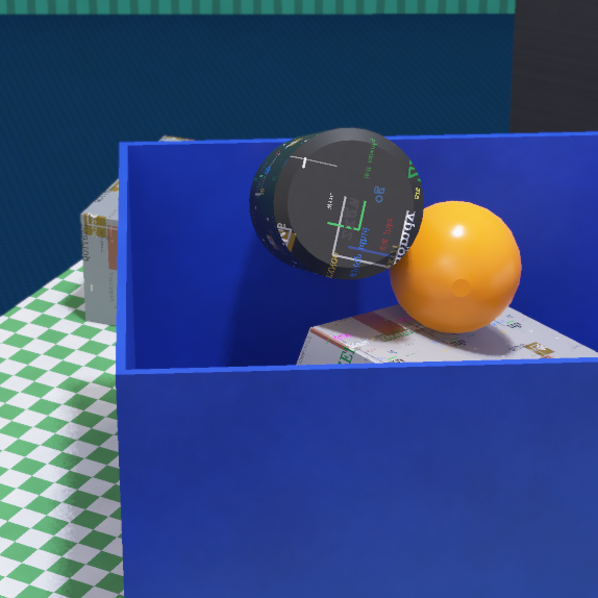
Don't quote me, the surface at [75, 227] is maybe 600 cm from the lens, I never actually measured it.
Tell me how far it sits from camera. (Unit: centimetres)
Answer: roughly 342.7 cm
